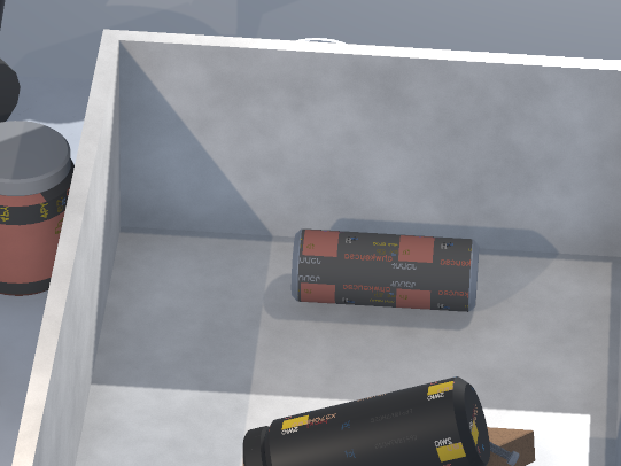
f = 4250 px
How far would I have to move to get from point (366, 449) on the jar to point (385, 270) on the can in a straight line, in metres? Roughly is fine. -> 0.4
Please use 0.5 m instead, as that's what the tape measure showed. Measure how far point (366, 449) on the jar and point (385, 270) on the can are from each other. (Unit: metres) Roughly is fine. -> 0.5
